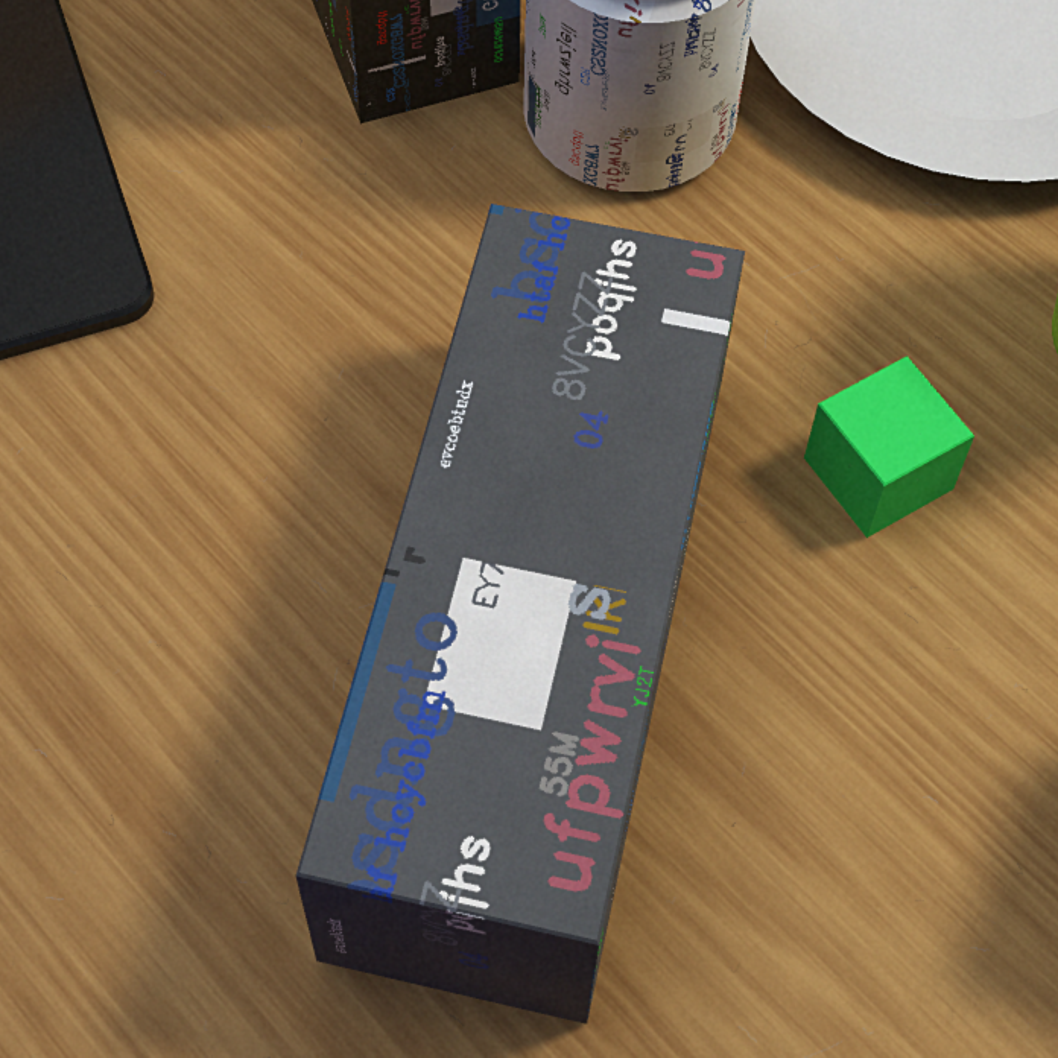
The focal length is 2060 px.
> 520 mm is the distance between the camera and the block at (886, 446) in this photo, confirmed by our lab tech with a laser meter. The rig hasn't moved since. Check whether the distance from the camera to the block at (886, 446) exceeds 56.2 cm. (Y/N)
N.
